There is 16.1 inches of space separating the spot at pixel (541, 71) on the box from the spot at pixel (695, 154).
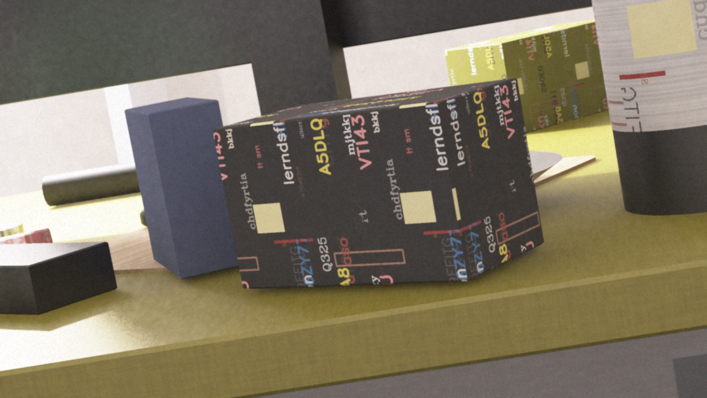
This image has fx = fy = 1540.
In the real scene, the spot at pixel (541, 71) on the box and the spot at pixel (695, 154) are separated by 16.1 inches, point to point.
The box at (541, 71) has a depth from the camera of 40.2 inches.
